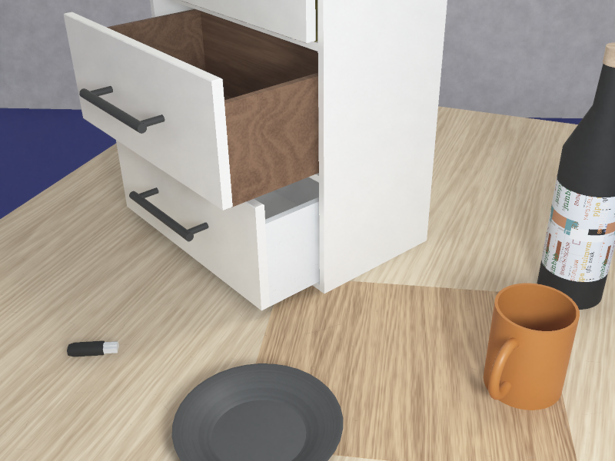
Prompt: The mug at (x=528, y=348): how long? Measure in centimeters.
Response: around 12.3 cm

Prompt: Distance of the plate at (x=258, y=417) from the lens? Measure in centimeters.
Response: around 69.3 cm

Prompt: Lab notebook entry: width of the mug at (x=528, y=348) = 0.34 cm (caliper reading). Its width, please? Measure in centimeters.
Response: That 0.34 cm doesn't fit this picture. I'd estimate 7.6 cm.

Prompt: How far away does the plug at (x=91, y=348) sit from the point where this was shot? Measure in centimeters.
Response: around 77.4 cm

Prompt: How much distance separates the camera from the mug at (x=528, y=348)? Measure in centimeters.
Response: around 66.4 cm

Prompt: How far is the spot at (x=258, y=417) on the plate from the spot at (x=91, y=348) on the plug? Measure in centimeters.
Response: around 21 cm

